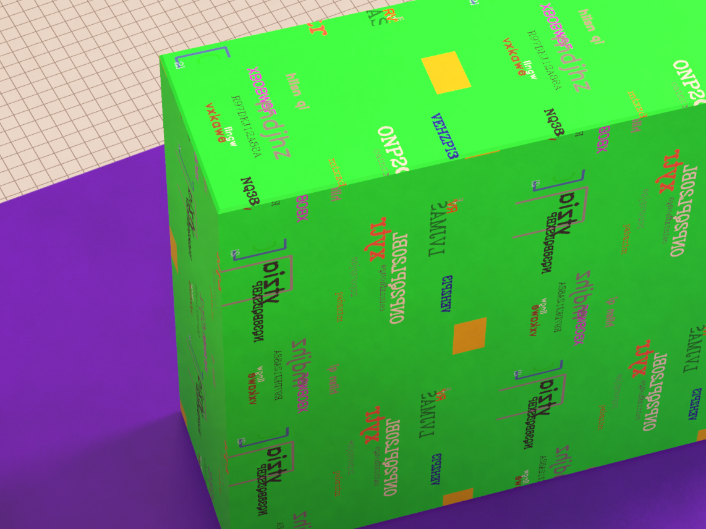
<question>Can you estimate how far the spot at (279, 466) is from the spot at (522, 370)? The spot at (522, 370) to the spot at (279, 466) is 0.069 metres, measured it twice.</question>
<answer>0.069 metres.</answer>
